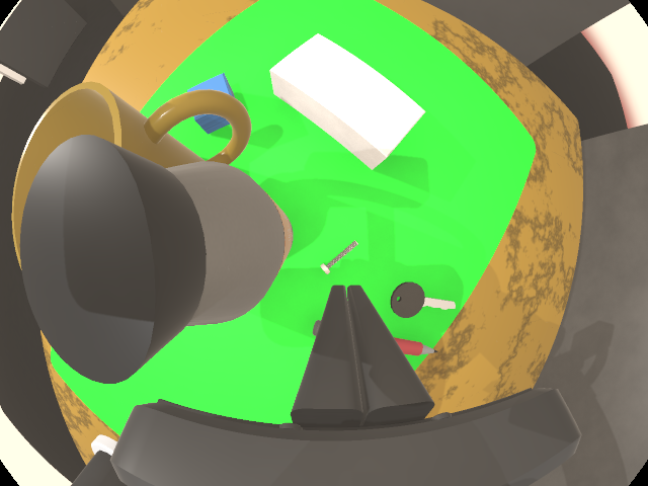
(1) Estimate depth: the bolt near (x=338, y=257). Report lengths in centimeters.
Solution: 16.1 centimetres
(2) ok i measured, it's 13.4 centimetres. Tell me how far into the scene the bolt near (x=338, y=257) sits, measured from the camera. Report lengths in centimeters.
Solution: 13.4 centimetres
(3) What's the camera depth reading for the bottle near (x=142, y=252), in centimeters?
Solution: 1.4 centimetres
